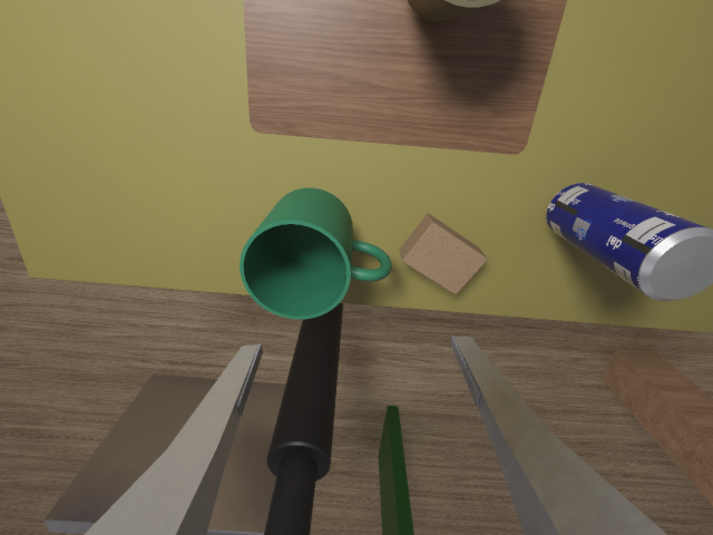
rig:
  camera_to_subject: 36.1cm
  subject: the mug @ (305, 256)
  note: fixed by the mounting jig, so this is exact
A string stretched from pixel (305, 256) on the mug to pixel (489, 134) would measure 21cm.
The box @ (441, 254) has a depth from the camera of 33cm.
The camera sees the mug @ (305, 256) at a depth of 36.1cm.
